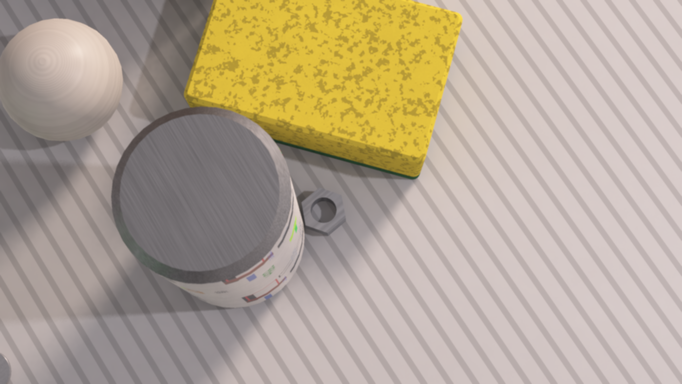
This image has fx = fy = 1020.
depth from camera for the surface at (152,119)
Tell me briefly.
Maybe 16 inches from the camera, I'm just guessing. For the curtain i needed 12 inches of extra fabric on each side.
20 inches from the camera.
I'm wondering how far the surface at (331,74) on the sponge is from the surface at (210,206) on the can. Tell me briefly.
Estimated: 5 inches.
